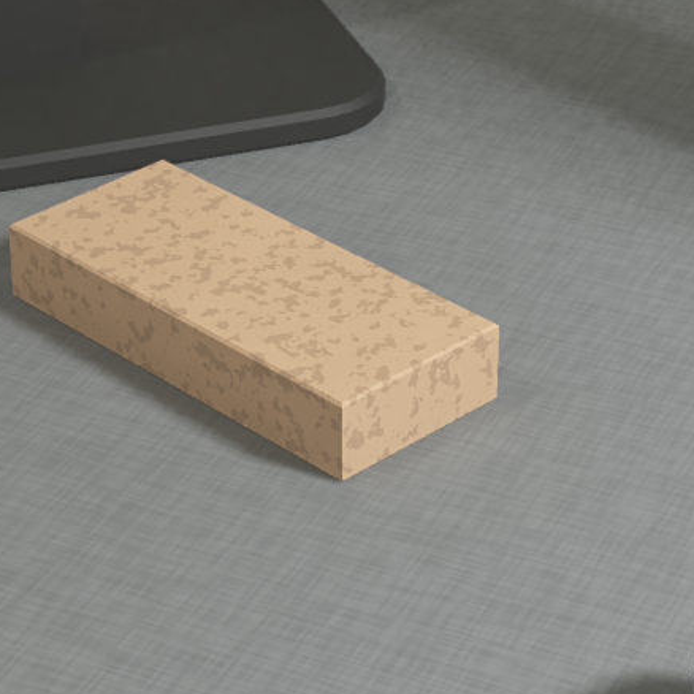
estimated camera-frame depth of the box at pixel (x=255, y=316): 67.6 centimetres.
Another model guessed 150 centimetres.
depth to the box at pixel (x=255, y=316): 67.6 centimetres.
